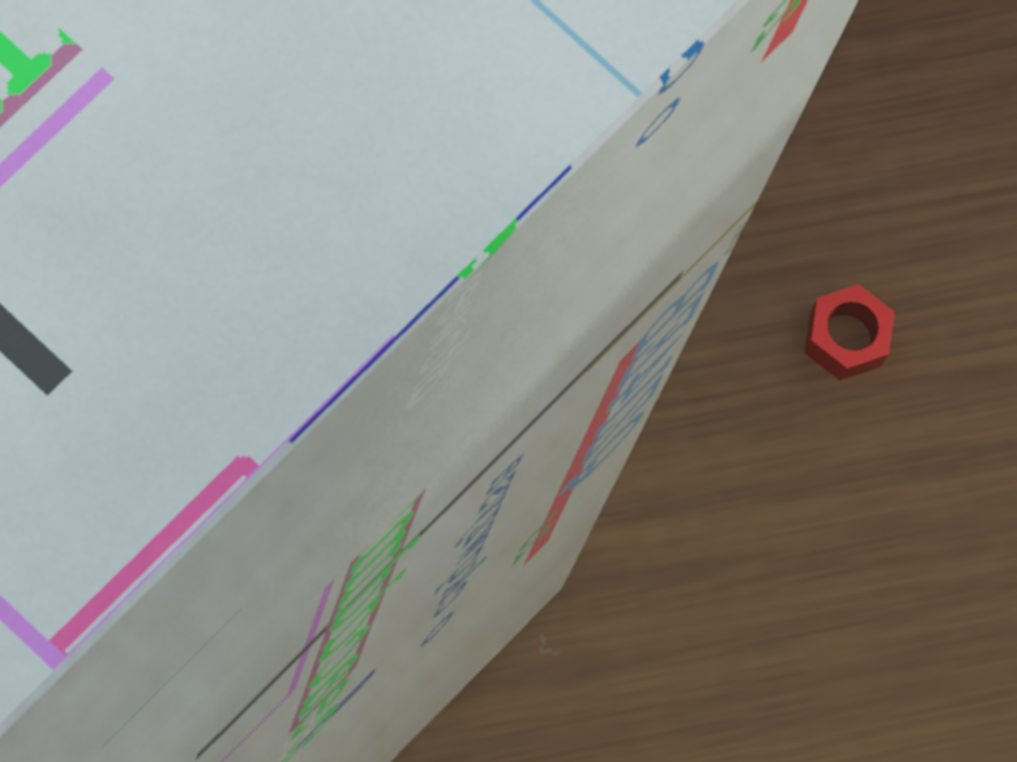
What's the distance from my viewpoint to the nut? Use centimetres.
The range from the camera to the nut is 86.2cm.
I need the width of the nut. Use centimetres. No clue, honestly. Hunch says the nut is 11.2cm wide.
The span of the nut from edge to edge is 1.3cm.
